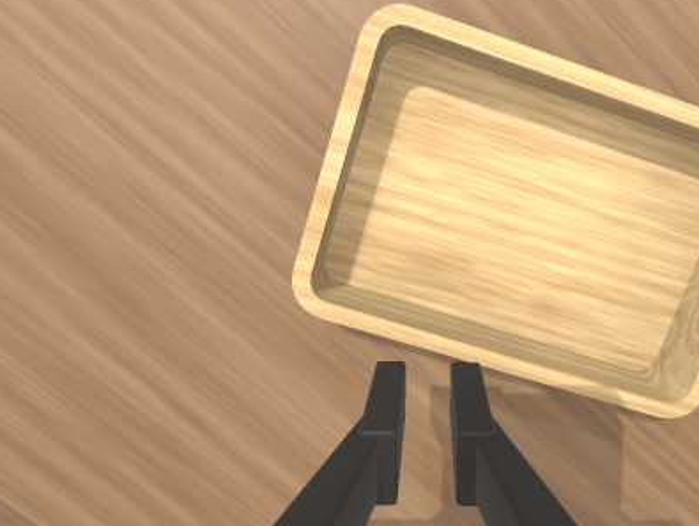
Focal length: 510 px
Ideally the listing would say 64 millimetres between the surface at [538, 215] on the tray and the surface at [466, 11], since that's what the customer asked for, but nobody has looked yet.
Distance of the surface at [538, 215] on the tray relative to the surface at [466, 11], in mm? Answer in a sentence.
The distance from the surface at [538, 215] on the tray to the surface at [466, 11] is 76 mm.
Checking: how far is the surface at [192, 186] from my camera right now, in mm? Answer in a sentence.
Measured from the camera, the surface at [192, 186] is 196 mm away.
